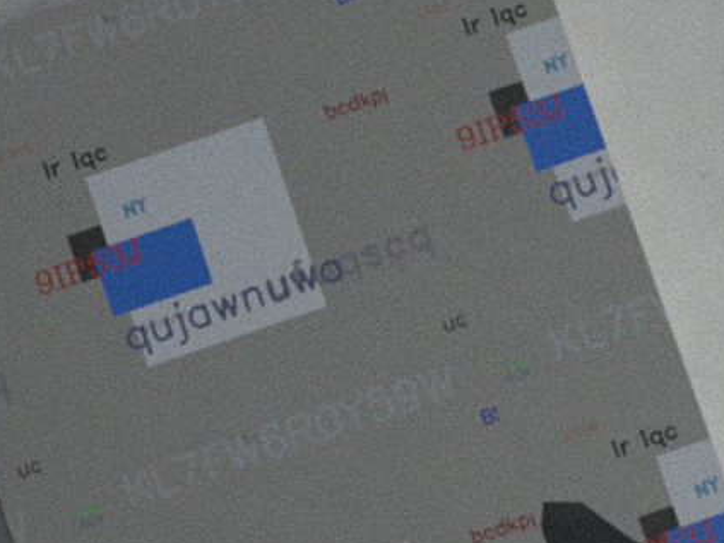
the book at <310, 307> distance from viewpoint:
0.229 m.
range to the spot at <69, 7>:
0.235 m.
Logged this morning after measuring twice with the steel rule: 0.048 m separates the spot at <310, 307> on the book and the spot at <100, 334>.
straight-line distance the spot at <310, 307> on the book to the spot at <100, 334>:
0.048 m.
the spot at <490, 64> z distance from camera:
0.229 m.
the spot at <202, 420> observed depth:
0.222 m.
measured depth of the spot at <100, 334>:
0.223 m.
